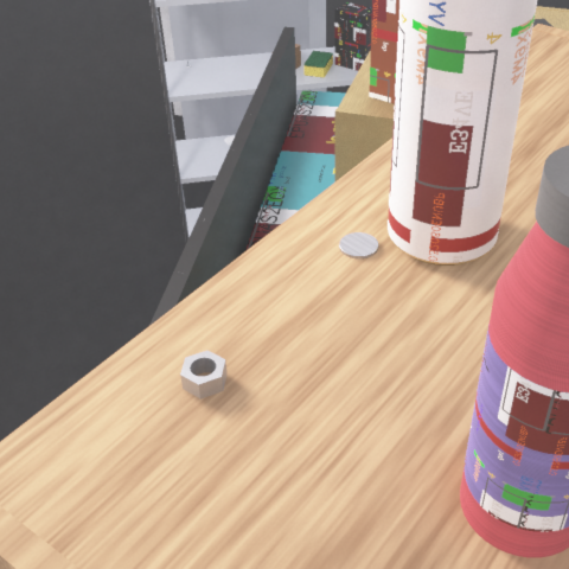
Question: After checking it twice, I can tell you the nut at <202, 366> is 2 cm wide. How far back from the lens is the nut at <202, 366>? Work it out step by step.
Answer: True span ≈ 2.0 cm (from the question)
Edges: (182, 381), (226, 367)
Apparent span = √((226 − 182)² + (381 − 367)²) = 46 px
Focal length ≈ 790 px
Distance = focal length × true span / apparent span = 790 × 2.0 / 46 = 34.3 cm
